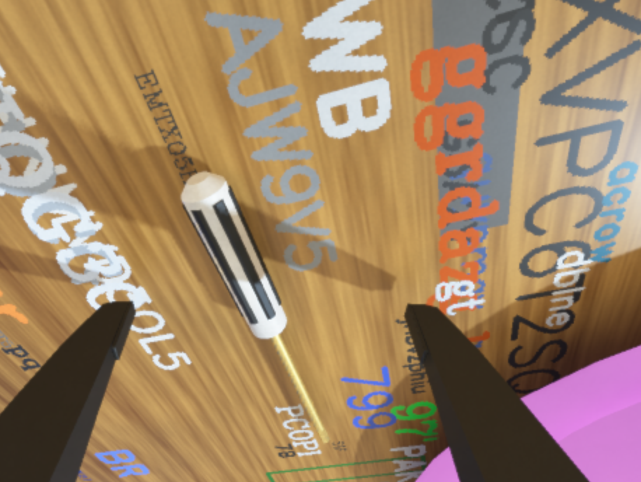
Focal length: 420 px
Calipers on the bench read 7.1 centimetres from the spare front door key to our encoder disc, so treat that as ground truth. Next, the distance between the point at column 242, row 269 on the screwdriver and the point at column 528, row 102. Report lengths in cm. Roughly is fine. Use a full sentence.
As the crow flies, the point at column 242, row 269 on the screwdriver to the point at column 528, row 102 is 7 centimetres.
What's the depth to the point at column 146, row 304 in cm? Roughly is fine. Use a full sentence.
Seen from the camera, the point at column 146, row 304 lies at a depth of 13 centimetres.
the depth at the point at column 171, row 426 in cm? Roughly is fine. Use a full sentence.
The range from the camera to the point at column 171, row 426 is 17 centimetres.
